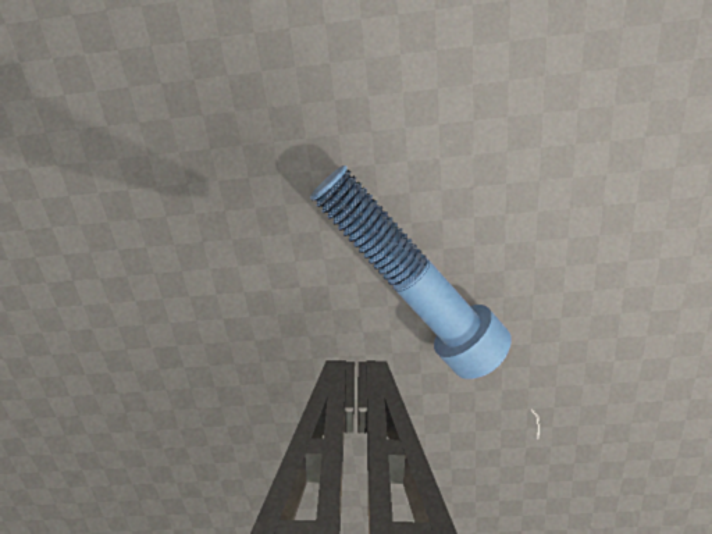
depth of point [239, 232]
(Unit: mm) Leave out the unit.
168

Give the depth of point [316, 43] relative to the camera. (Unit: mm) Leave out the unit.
142

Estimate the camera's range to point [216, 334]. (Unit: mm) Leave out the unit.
187

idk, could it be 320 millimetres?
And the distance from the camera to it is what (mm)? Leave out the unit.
187

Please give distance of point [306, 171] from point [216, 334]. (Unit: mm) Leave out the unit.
77

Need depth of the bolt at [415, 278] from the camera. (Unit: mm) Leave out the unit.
151

